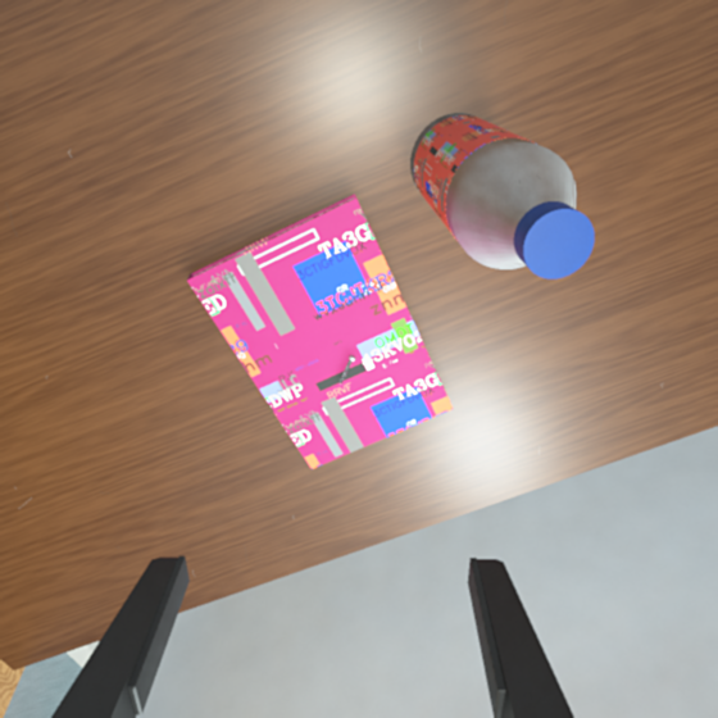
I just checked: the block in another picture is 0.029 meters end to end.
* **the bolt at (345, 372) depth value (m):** 0.46
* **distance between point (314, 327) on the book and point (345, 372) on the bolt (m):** 0.045
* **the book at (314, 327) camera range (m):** 0.443
